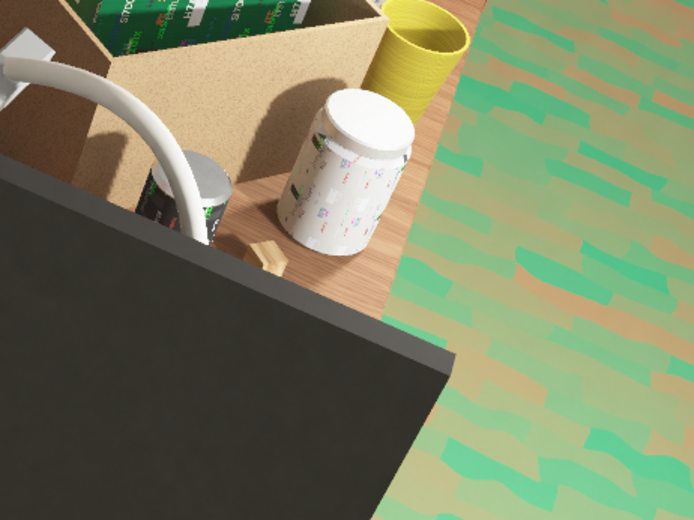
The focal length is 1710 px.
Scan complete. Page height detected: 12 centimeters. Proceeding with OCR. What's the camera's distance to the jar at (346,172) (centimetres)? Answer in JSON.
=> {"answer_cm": 144.4}
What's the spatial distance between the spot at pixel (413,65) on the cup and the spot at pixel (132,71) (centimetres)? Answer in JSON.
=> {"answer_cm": 37.2}
